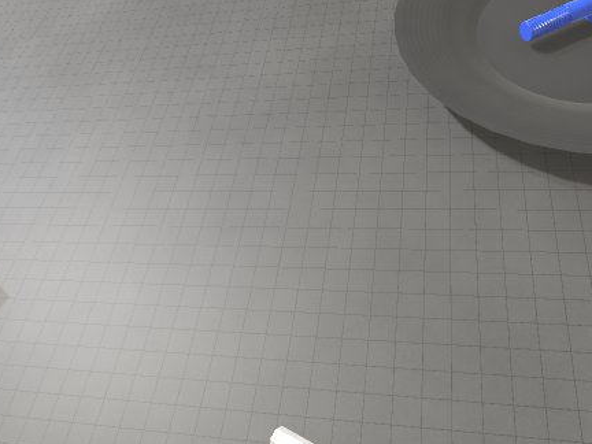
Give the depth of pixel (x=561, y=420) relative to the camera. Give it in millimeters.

139 mm.

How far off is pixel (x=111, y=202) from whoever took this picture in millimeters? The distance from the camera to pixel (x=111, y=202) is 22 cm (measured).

220 mm.

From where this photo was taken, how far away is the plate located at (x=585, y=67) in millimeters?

204 mm.

